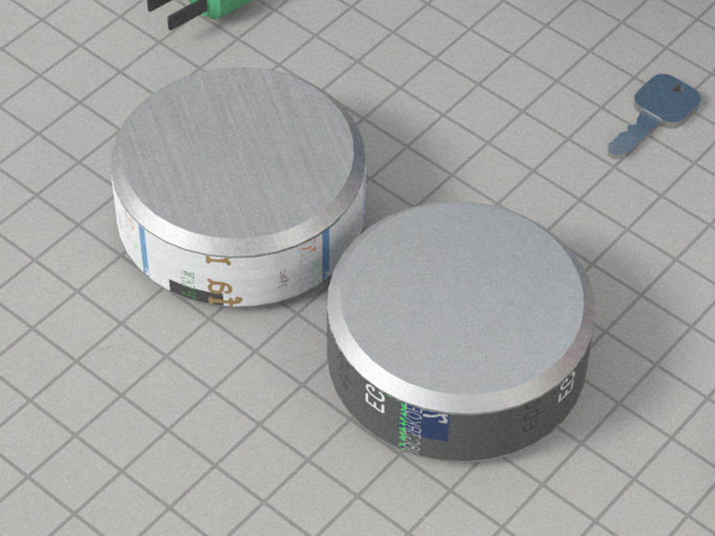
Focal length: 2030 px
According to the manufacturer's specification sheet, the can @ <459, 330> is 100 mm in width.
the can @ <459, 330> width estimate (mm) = 100
